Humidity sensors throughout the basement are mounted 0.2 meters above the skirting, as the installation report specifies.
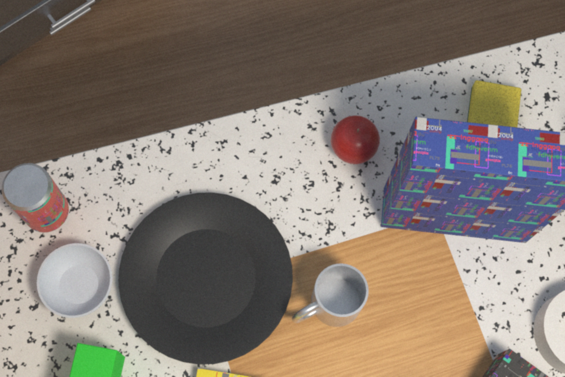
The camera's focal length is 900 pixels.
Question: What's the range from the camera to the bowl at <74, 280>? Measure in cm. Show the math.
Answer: Actual span ≈ 10.1 cm
Edge pixels: (37, 280), (111, 280)
Span in the image = 111 - 37 = 74 px
Distance from the camera = focal length × actual span / span in the image = 900 × 10.1 / 74 = 122.8 cm
